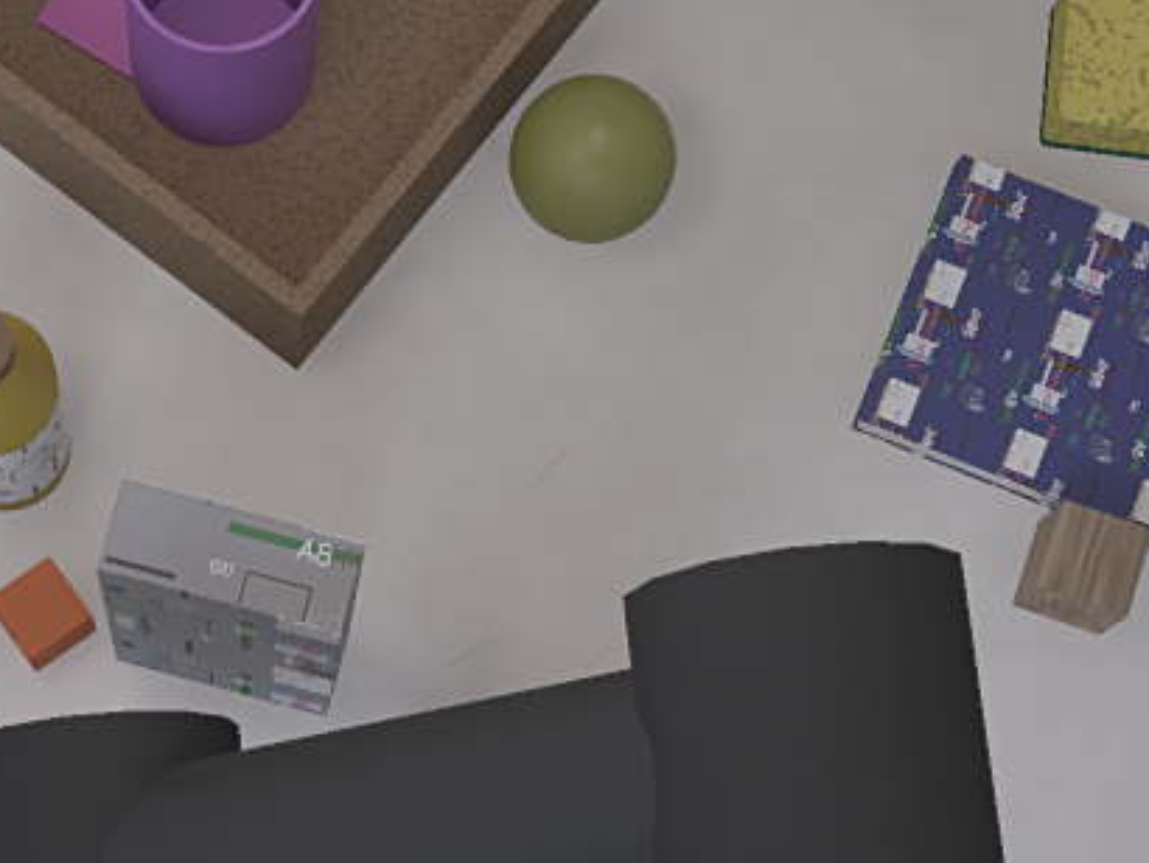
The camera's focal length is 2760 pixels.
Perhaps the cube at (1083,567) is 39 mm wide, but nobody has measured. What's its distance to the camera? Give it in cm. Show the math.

True size ≈ 4.6 cm
Opposite edges: (1029, 549), (1135, 585)
Apparent size = √((1135 − 1029)² + (585 − 549)²) = 112 px
Distance from the camera = focal length × true size / apparent size = 2760 × 4.6 / 112 = 113.4 cm
